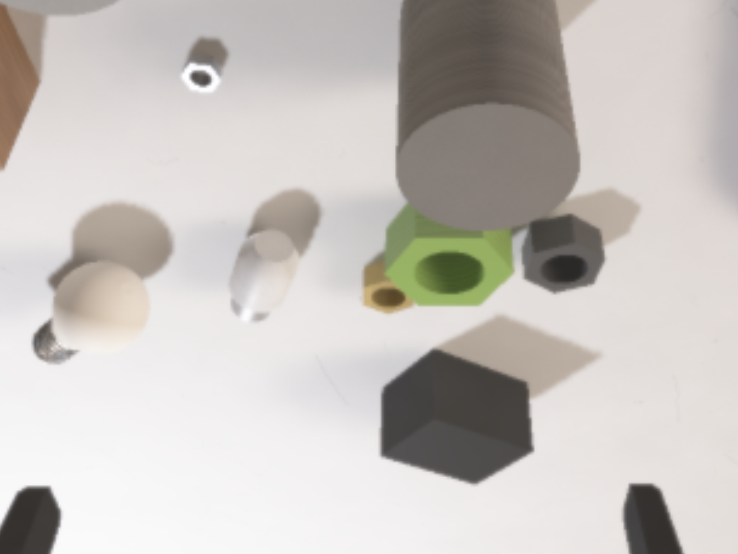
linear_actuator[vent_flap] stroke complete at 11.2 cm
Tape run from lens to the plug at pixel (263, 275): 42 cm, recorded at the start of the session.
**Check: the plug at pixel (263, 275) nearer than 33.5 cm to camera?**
no

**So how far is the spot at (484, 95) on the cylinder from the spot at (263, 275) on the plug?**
18.6 cm

